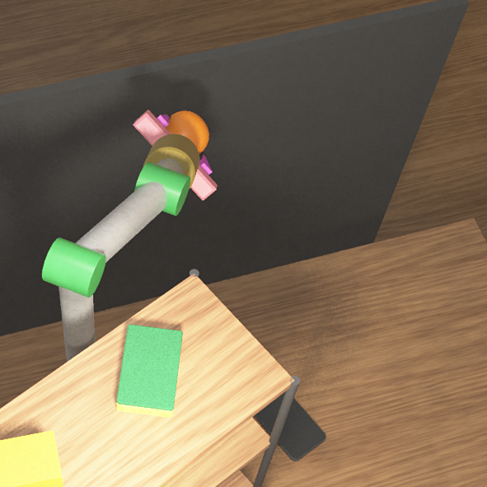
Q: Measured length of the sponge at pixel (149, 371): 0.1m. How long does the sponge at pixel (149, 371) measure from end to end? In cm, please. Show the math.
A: True span = 10.0 cm (given)
No estimate is needed, so the answer is 10.0 cm.
